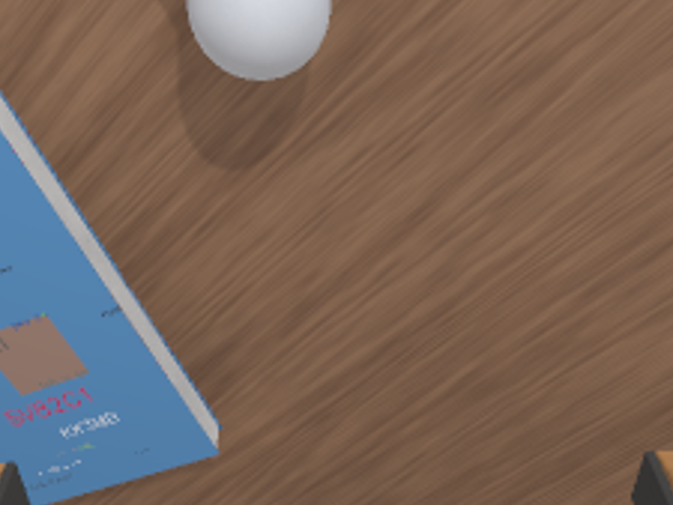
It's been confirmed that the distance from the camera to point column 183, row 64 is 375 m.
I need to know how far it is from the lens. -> About 375 mm, going by the photo. Is 375 m a typo?
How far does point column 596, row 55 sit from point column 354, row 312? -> Just about 180 mm.
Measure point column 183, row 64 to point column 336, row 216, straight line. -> About 107 mm.
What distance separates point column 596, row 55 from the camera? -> Approximately 378 mm.
